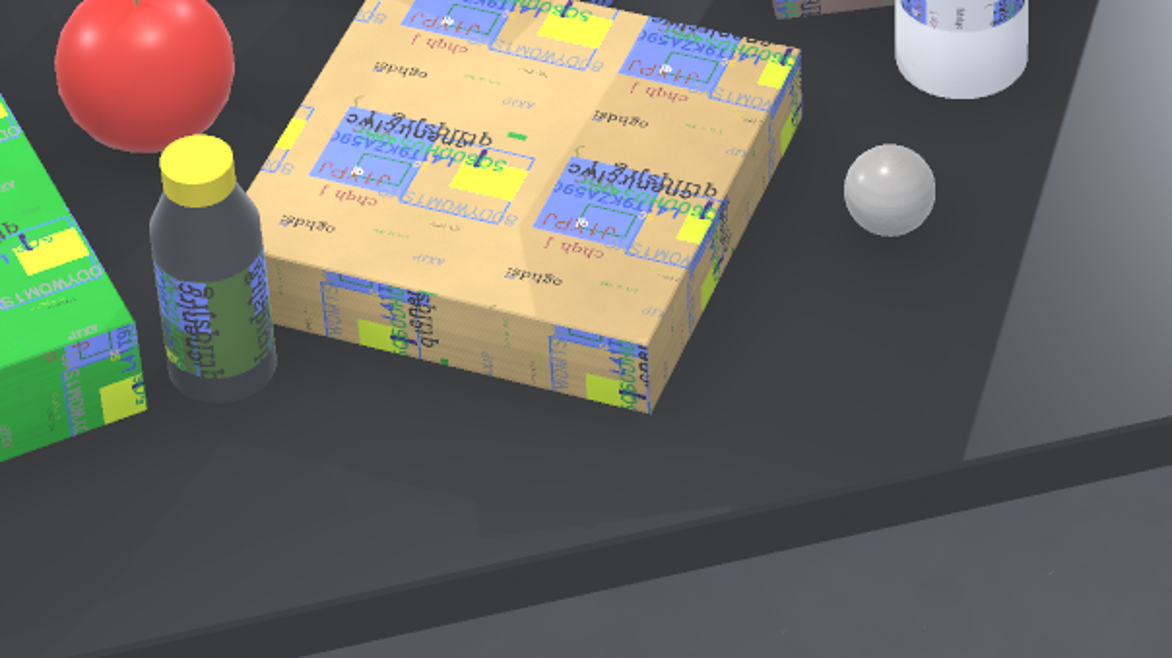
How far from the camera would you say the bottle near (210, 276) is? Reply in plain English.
Close to 2.08 meters.
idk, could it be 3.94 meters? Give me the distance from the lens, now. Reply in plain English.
2.08 meters.
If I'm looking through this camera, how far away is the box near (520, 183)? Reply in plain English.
Looks like 2.17 meters.
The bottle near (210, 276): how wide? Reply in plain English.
Around 0.04 meters, I'd say.
